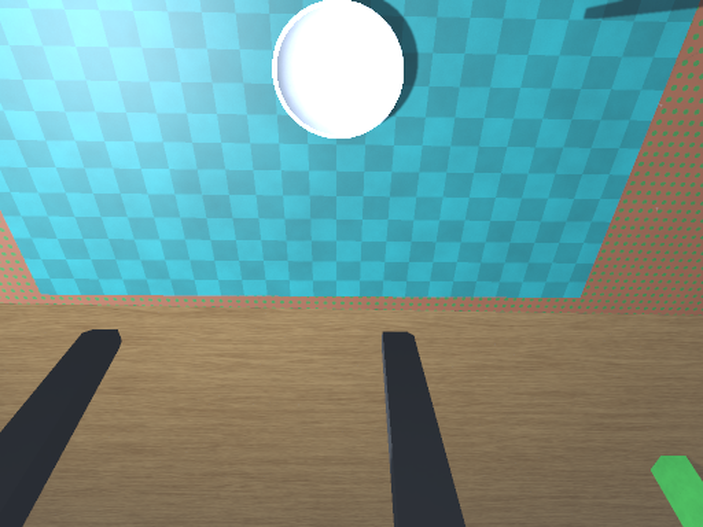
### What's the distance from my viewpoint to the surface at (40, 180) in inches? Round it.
15 in

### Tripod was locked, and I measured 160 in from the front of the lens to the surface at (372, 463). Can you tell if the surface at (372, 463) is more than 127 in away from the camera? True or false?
true

